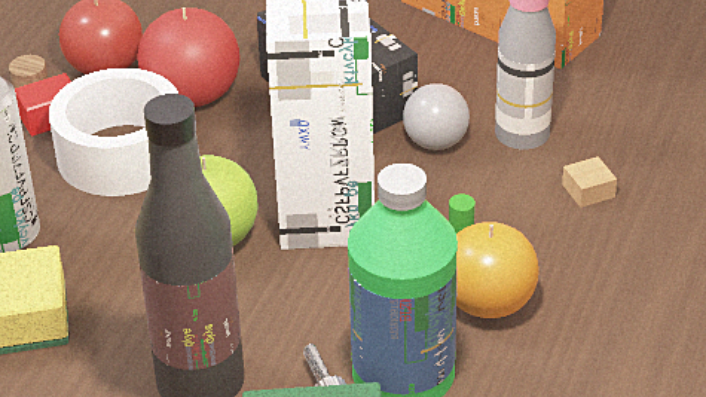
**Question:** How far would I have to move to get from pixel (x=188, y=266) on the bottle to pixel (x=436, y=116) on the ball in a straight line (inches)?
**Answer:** 12.6 inches

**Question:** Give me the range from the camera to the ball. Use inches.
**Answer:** 49.9 inches

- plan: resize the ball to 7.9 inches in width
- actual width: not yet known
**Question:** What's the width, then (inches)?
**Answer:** 1.9 inches

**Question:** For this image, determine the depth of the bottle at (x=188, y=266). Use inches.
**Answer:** 39.7 inches

